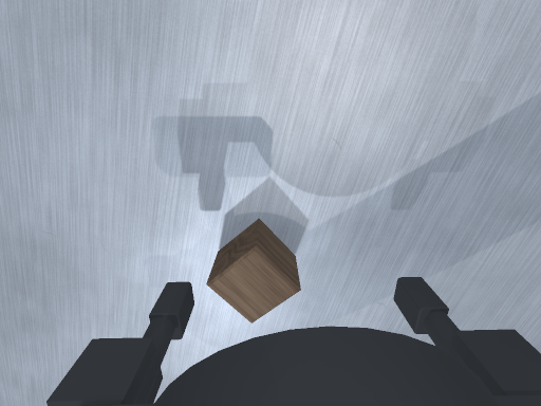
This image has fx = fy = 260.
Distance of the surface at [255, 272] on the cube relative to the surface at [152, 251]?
69 millimetres
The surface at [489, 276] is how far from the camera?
153 millimetres
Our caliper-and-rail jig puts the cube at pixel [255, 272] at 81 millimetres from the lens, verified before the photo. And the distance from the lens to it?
81 millimetres
